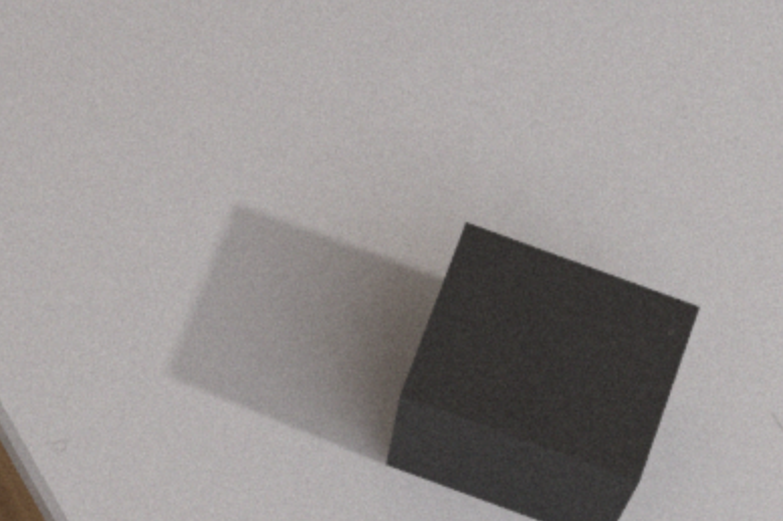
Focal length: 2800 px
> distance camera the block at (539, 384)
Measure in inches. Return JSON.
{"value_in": 19.5}
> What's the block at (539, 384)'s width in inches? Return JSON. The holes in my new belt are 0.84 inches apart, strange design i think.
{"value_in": 1.8}
